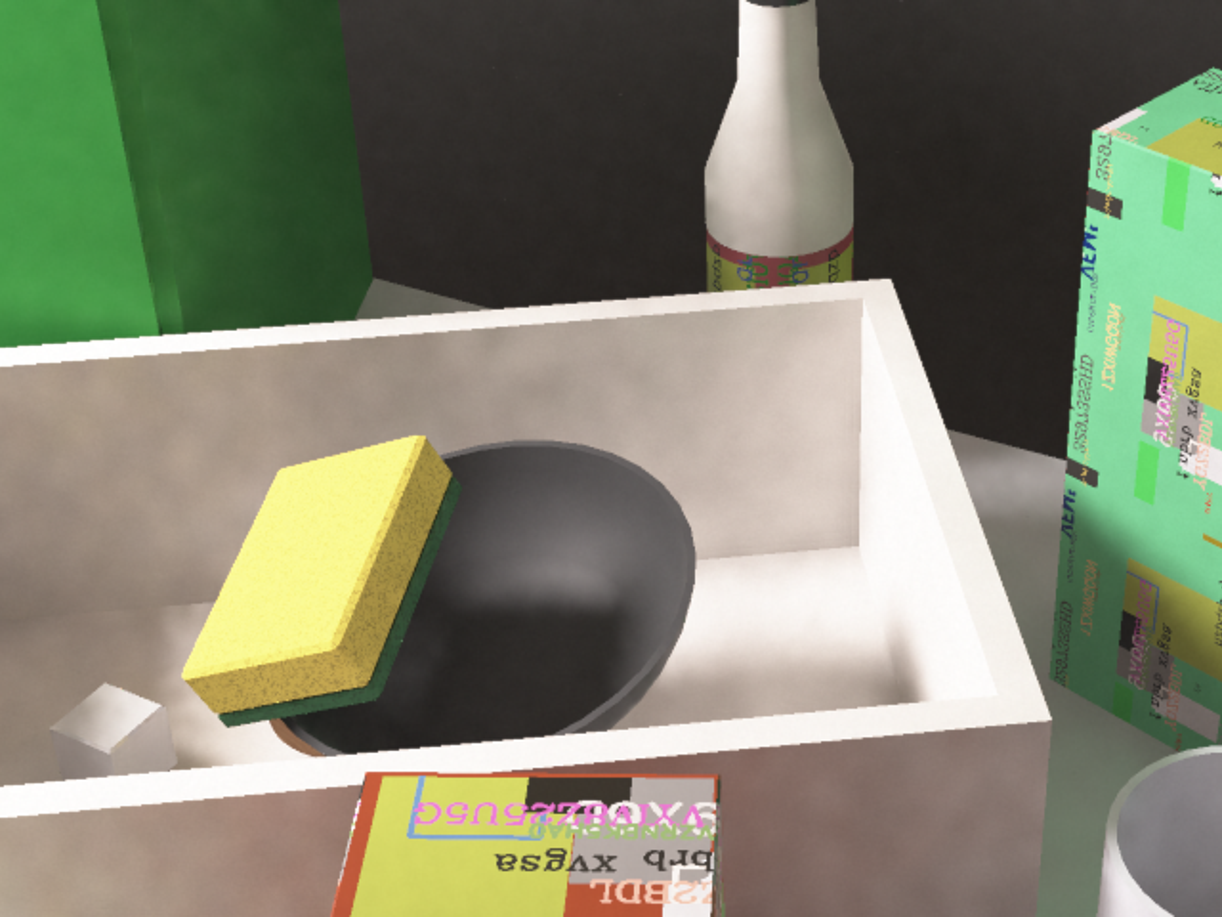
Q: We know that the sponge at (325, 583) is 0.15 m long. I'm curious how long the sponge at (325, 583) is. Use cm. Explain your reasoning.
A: Real size ≈ 15.0 cm (as stated)
There's nothing to calculate: the length is 15.0 cm.
